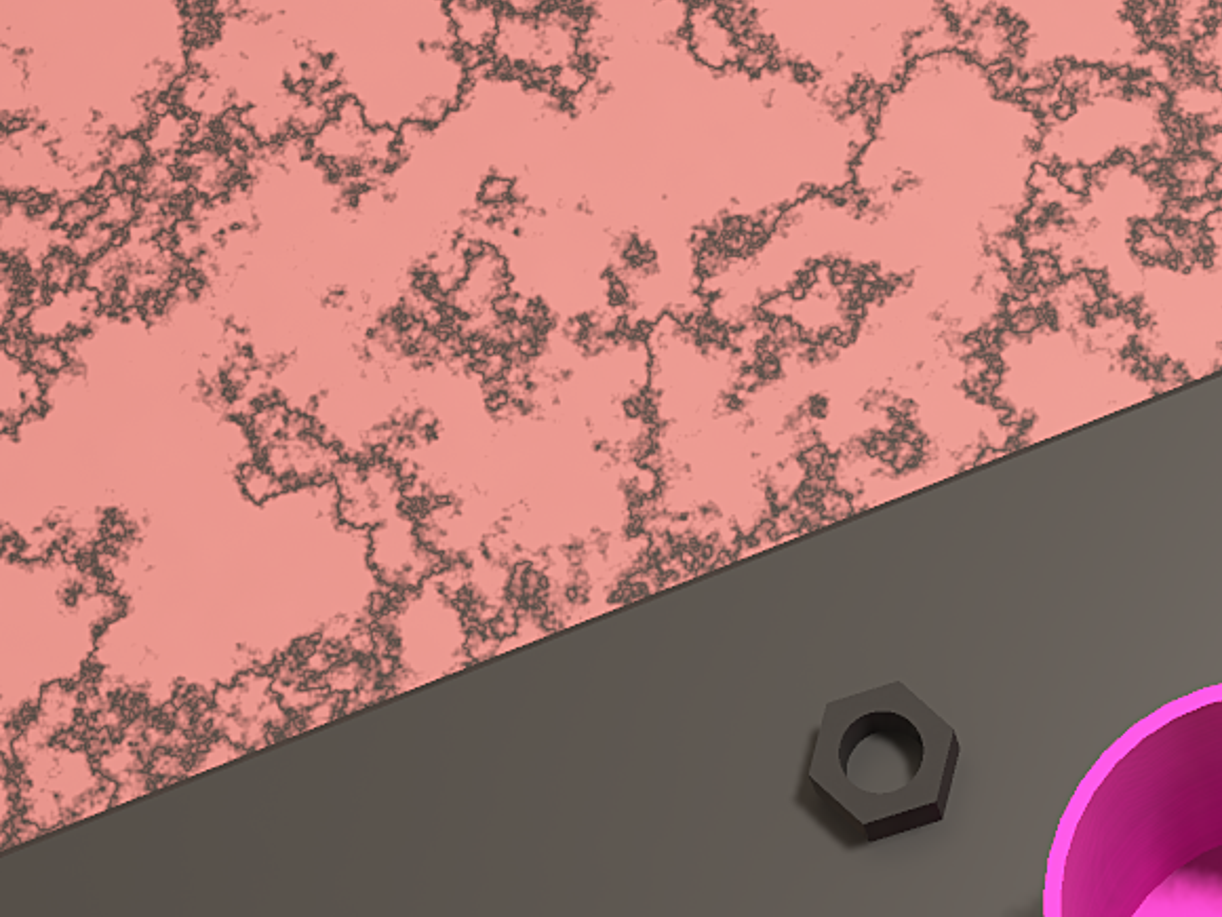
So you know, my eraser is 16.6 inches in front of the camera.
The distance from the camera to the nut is 46.5 inches.
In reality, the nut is 1.1 inches wide.
